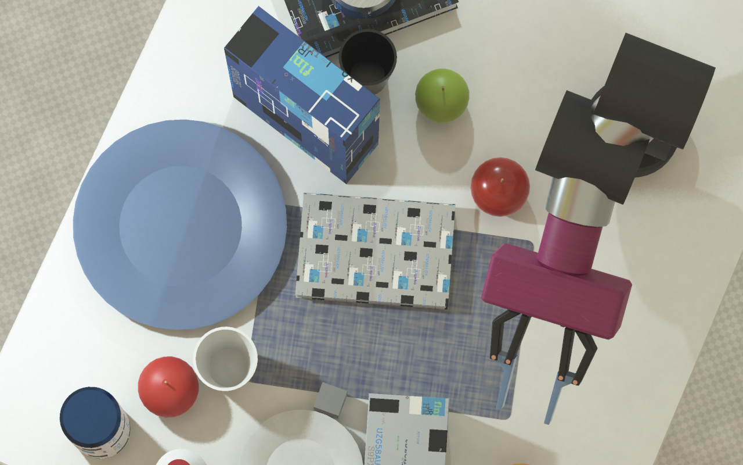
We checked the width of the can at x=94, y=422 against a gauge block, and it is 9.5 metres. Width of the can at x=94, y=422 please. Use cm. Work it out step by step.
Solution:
9.5 metres can't be right, so I'll go by the picture.
Depth ≈ 273.5 cm
Edge pixels: (73, 444), (116, 401)
Apparent size = sqrt((116 - 73)^2 + (444 - 401)^2) = 61 px
Focal length ≈ 2550 px
Physical size = depth * apparent size / focal length = 273.5 * 61 / 2550 = 6.5 cm
